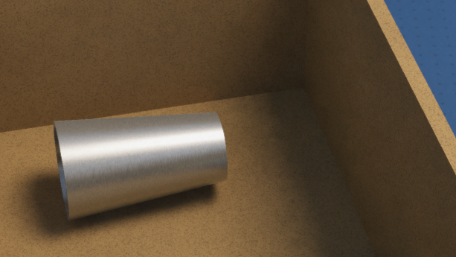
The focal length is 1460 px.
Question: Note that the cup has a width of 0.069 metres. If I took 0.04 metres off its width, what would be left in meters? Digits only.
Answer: 0.029

